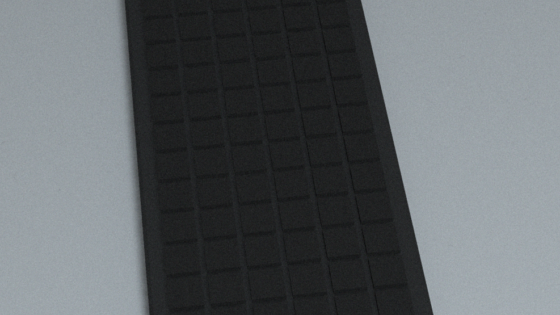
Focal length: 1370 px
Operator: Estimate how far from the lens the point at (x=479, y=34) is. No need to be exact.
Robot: 76 cm
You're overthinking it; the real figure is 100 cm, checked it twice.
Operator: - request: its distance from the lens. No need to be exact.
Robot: 100 cm
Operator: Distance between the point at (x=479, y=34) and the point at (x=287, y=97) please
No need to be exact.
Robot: 16 cm
